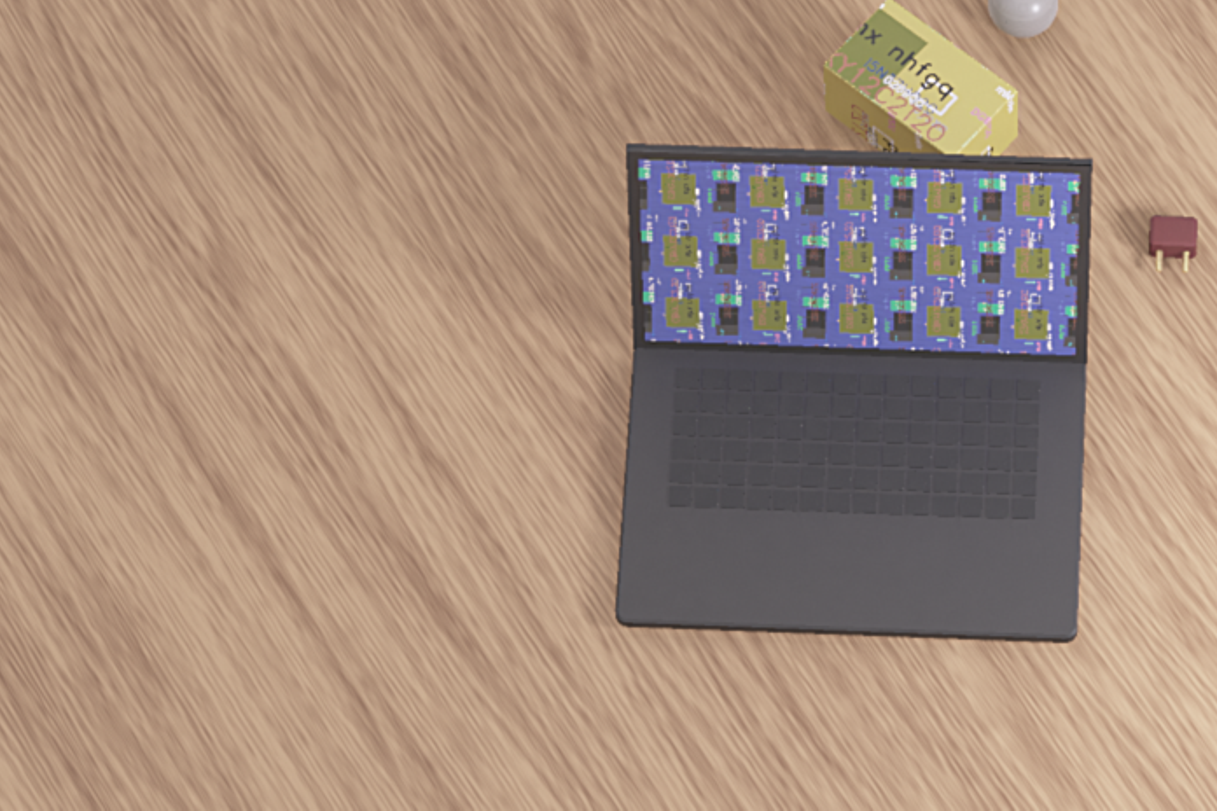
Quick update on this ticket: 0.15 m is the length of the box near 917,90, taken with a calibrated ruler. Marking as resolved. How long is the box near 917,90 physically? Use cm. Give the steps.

Physical size = 15.0 cm (from the question)
There's nothing to calculate: the length is 15.0 cm.
